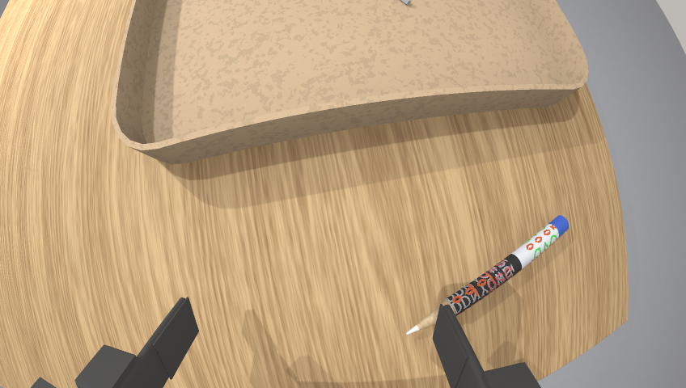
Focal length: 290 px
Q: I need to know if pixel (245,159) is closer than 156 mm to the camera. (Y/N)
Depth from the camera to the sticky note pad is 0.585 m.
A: Y.
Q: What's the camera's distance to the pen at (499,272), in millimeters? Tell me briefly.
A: 121 mm from the camera.
